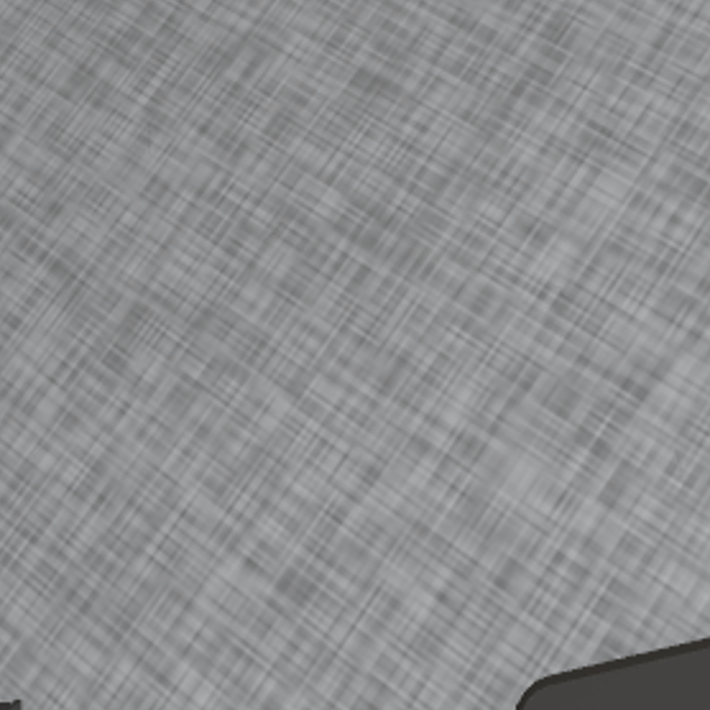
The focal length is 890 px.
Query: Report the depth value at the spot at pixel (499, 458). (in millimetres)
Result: 206 mm
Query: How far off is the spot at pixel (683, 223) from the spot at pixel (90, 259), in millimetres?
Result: 155 mm
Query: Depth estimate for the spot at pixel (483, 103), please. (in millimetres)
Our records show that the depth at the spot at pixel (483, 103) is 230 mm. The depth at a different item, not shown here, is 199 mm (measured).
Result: 230 mm
